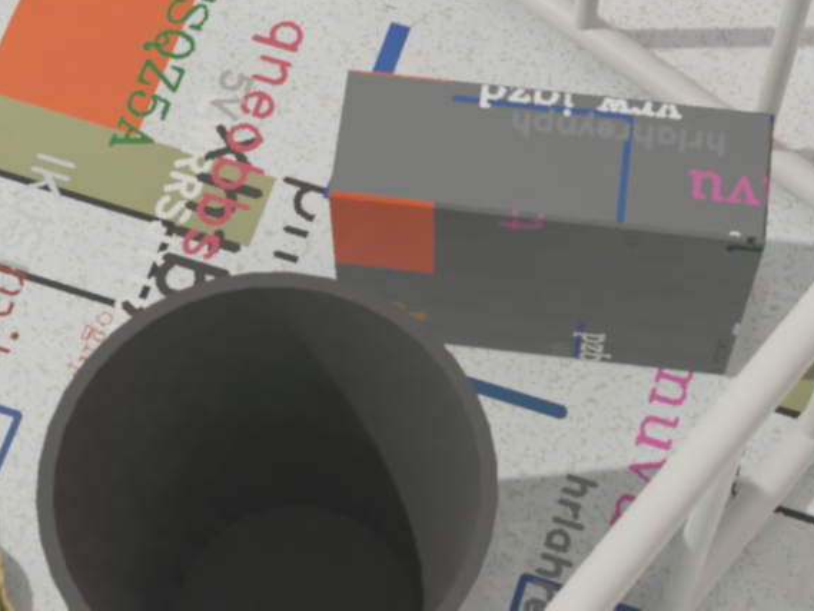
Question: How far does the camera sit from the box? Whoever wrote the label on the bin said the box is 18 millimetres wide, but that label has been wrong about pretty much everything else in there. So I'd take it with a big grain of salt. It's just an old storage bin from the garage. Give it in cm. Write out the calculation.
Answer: Actual size: about 8.5 cm
Opposite edges: (329, 200), (764, 246)
Size in the image = sqrt((764 - 329)^2 + (246 - 200)^2) = 437 px
Focal length: about 2290 px
Distance from the camera = focal length * actual size / size in the image = 2290 * 8.5 / 437 = 44.5 cm
